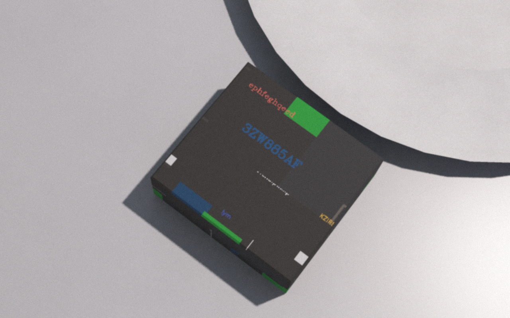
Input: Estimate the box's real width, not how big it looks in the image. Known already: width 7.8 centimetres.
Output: 7.8 centimetres
